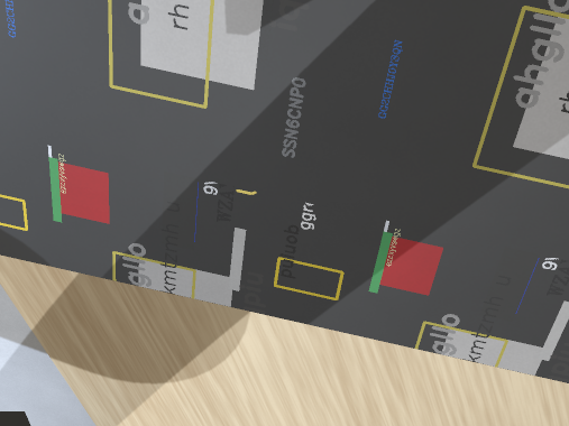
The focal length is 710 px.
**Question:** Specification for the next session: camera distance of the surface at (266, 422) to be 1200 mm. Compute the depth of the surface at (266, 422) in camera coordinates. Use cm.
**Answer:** roughly 32.3 centimeters

